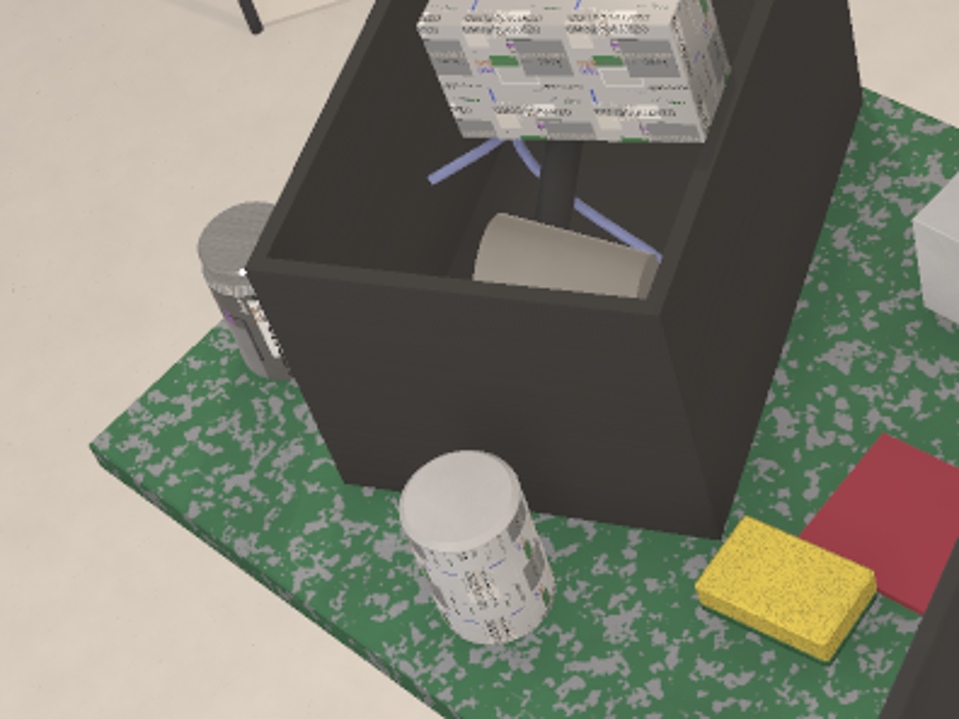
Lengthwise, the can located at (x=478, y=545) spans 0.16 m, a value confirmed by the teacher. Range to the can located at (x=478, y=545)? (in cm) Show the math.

Real span: about 16.0 cm (as stated)
Opposite edges: (441, 456), (514, 638)
Span in the image = sqrt((514 - 441)^2 + (638 - 456)^2) = 196 px
Focal length: about 2350 px
Distance from the camera = focal length * real span / span in the image = 2350 * 16.0 / 196 = 191.8 cm
